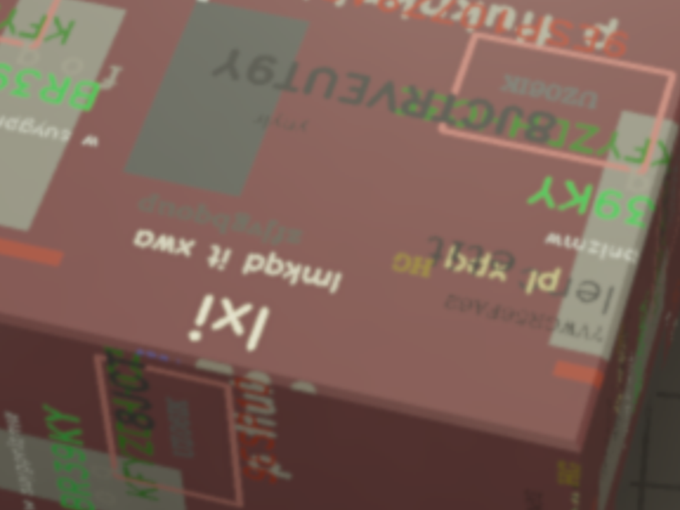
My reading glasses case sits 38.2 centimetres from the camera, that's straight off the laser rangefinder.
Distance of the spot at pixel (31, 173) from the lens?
36.5 centimetres
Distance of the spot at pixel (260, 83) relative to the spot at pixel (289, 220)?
2.1 centimetres
